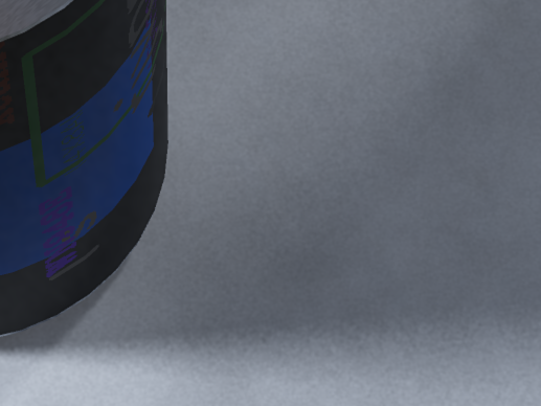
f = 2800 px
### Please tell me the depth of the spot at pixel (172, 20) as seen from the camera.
49.9cm.

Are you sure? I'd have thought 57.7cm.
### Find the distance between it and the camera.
49.9cm.

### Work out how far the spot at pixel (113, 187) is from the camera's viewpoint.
44.4cm.

